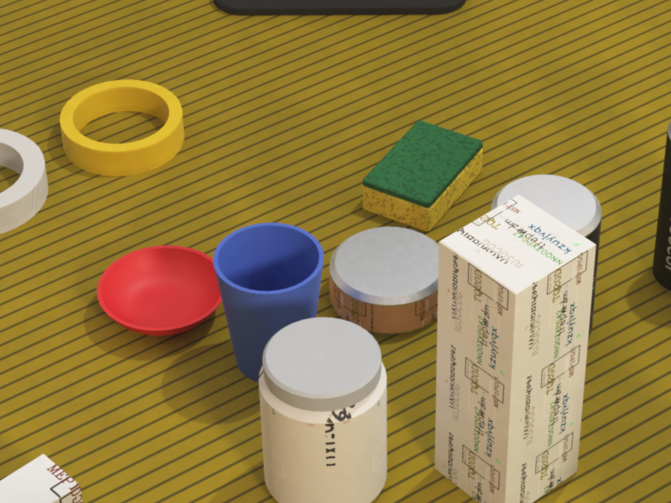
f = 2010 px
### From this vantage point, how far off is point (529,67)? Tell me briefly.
165.9 centimeters, roughly.

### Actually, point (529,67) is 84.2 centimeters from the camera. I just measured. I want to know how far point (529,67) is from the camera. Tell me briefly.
The camera is 84.2 centimeters from point (529,67).

